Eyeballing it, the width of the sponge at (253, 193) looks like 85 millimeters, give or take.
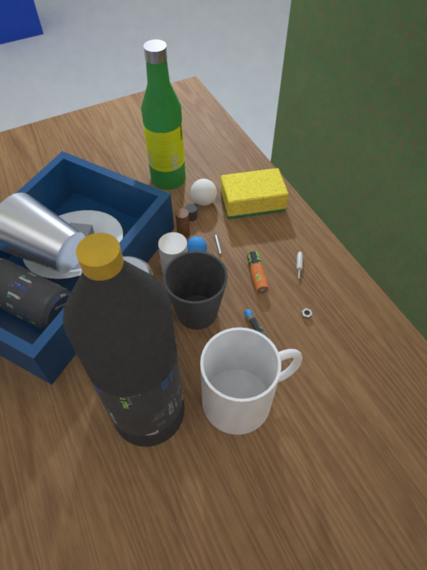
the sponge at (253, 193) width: 71 millimeters
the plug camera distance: 694 millimeters
